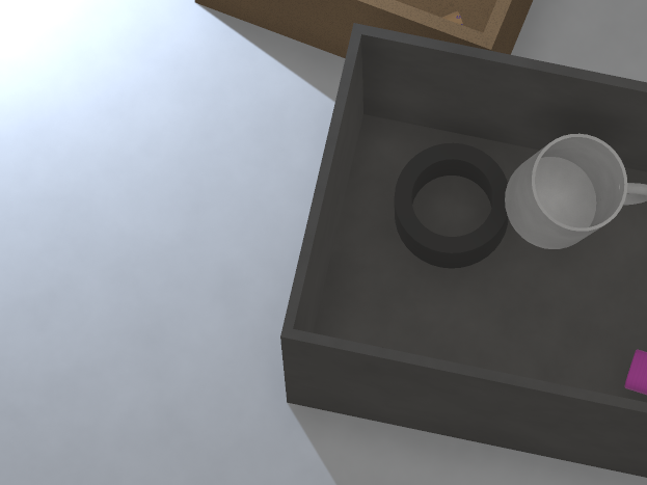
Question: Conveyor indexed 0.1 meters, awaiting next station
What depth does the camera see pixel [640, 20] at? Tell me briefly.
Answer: 3.9 meters, roughly.

